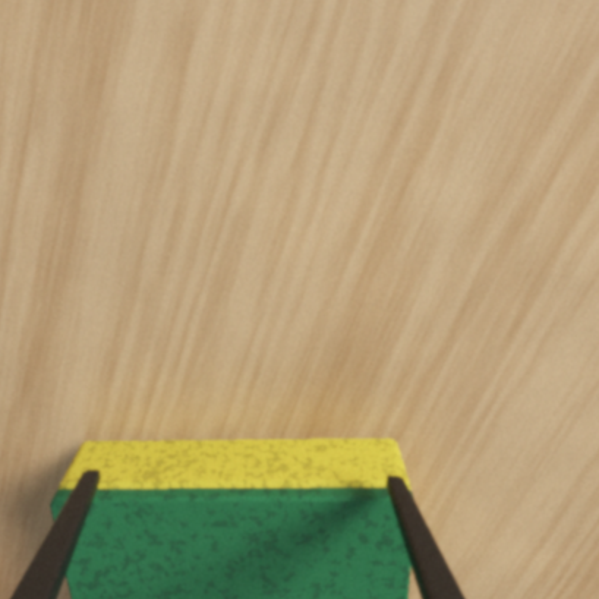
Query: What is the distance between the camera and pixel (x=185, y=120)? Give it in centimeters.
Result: Roughly 15.8cm
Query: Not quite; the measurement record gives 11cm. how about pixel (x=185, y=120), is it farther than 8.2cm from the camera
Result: Yes
